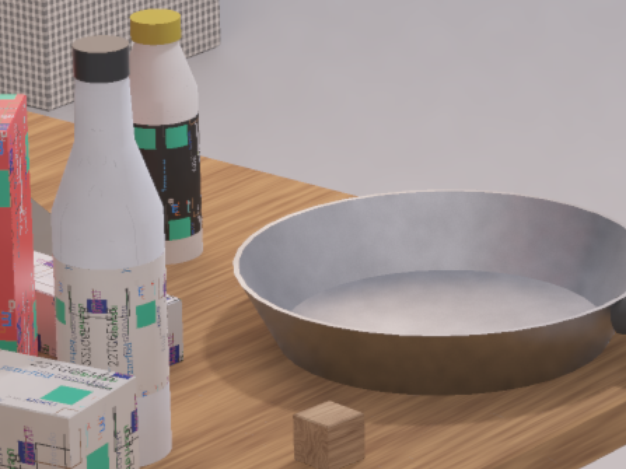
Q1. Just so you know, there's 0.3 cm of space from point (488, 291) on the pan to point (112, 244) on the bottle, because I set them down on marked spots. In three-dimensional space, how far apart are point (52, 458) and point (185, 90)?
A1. 0.4 m.

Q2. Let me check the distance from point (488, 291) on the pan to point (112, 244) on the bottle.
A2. It looks closer to 0.3 m, so I'd double-check that 0.3 cm.

